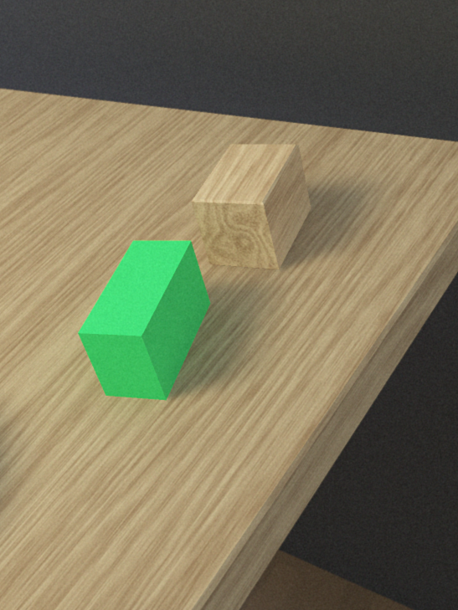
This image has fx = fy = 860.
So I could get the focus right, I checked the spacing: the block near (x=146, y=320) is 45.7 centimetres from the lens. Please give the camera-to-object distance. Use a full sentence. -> The distance between the lens and the block near (x=146, y=320) is 45.7 centimetres.
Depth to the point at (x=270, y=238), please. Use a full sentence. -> The depth at the point at (x=270, y=238) is 52.9 centimetres.
